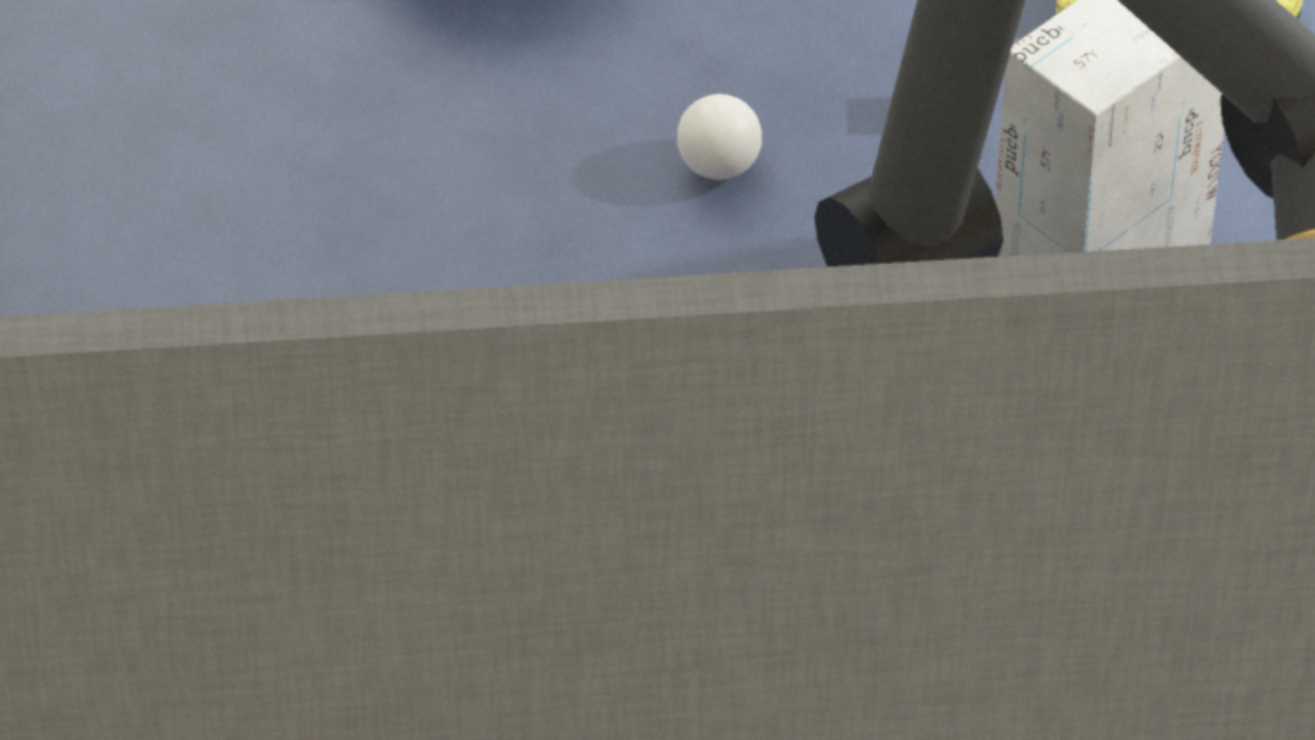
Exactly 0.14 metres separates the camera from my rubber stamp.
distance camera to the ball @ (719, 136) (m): 2.8
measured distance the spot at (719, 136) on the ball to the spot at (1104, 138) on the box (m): 0.2
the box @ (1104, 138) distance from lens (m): 2.6
